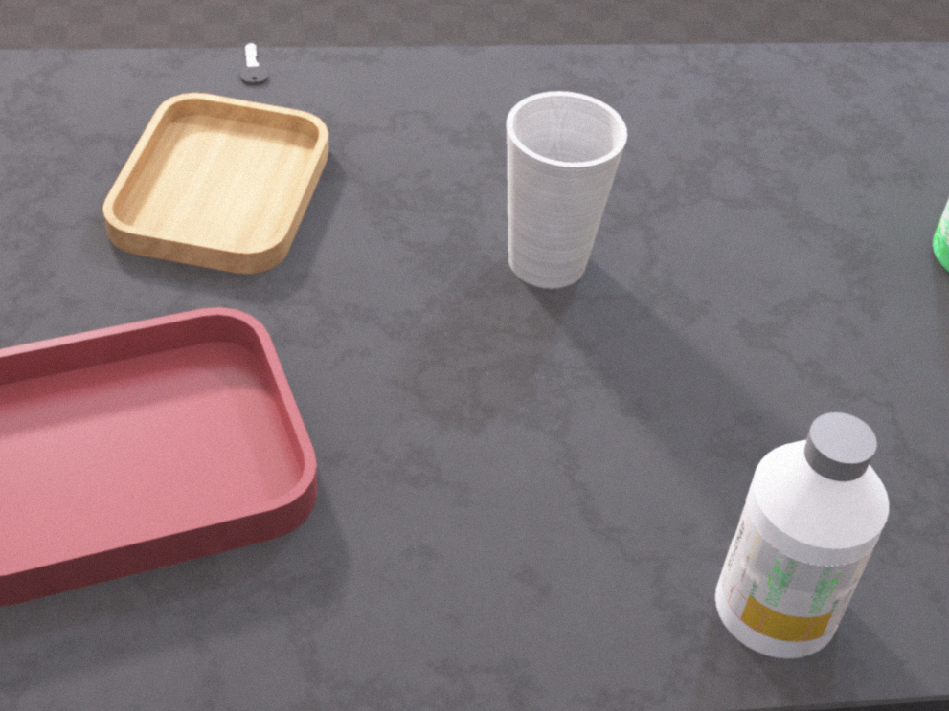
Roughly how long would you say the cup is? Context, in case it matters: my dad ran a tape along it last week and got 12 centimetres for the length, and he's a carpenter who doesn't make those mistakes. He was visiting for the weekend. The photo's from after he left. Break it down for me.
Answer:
True size ~ 12.0 cm (your figure)
Answer: 12.0 cm
